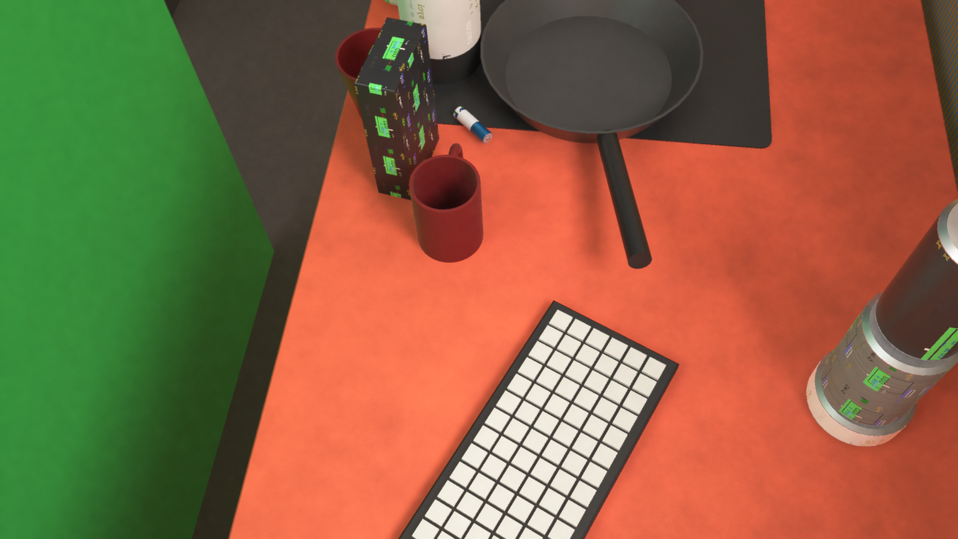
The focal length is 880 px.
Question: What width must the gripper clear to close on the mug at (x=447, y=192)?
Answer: About 6.4 centimetres.

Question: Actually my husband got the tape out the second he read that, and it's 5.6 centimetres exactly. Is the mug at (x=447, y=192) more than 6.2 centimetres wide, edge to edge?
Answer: Nope.

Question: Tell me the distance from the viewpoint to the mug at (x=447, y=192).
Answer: The camera is 77.1 centimetres from the mug at (x=447, y=192).

